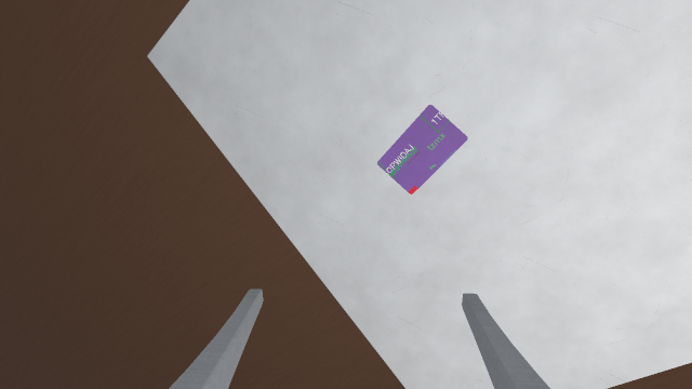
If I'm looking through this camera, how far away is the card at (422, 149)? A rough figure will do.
36cm.
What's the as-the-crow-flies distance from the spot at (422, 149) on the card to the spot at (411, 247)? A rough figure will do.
12cm.
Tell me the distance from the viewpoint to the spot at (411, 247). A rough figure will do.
40cm.
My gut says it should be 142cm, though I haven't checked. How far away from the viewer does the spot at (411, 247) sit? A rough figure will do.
40cm.
